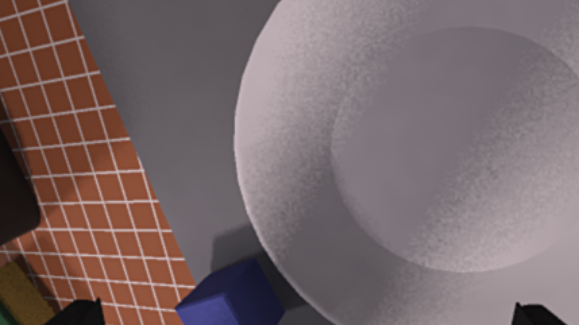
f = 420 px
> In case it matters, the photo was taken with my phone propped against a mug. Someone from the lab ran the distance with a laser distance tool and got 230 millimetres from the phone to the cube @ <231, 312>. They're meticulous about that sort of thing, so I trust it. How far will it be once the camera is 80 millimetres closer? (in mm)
150
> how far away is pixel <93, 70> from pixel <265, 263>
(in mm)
161
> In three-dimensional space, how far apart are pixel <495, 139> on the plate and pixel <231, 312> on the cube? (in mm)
161
